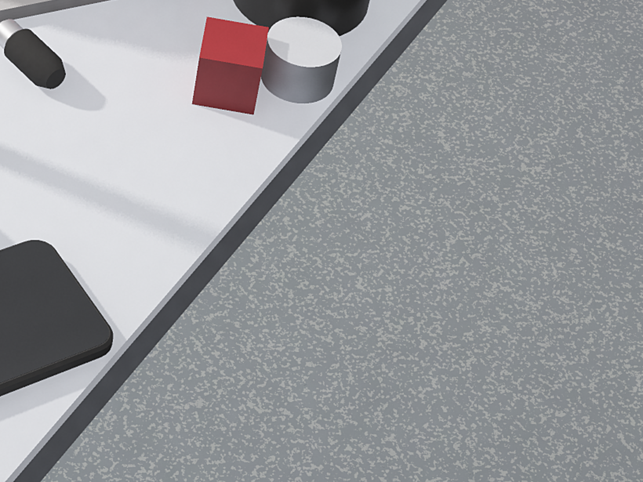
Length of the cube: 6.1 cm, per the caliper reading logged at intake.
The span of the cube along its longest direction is 6.1 cm.
